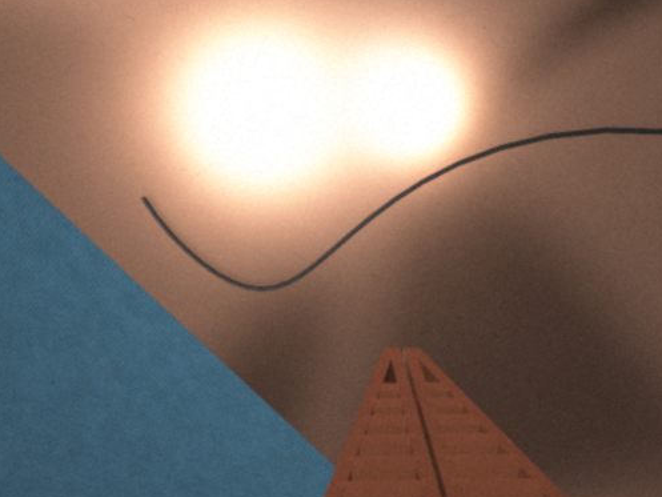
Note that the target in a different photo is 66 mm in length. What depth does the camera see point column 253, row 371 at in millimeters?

363

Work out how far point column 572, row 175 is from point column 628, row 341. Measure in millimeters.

121

